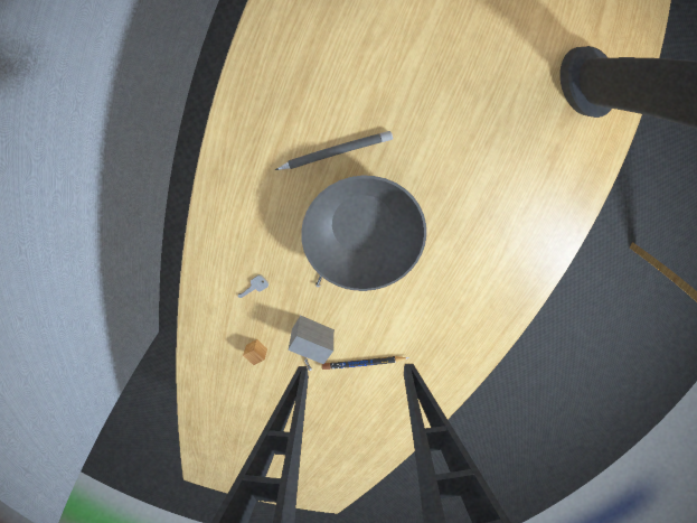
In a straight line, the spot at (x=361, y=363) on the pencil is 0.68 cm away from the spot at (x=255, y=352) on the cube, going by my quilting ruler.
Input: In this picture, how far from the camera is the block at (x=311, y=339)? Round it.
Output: Approximately 39 cm.
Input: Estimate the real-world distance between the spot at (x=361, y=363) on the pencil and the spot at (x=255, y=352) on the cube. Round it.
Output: Roughly 16 cm. The 0.68 cm figure must have the wrong number or unit.
